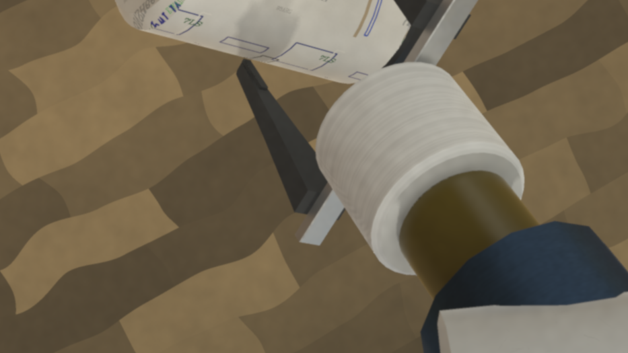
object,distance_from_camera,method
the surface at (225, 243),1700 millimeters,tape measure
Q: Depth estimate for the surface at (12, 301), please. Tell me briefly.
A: The range from the camera to the surface at (12, 301) is 1699 millimeters.
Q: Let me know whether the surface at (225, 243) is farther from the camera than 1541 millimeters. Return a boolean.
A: true
